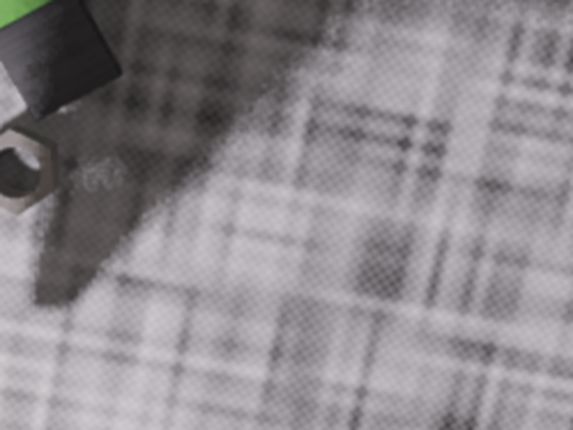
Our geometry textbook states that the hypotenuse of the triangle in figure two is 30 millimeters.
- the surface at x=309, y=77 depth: 133 millimeters
